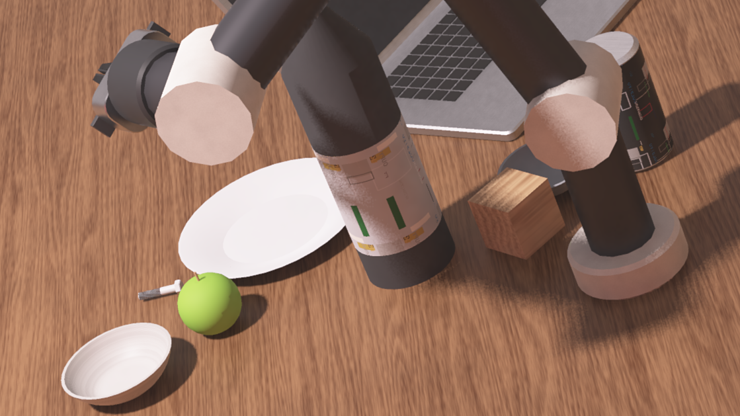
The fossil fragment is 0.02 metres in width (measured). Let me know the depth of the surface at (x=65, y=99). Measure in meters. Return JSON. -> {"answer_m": 3.13}
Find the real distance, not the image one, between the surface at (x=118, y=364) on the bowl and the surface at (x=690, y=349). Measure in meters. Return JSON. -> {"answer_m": 0.59}
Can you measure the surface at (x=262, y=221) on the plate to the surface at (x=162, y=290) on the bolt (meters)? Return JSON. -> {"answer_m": 0.13}
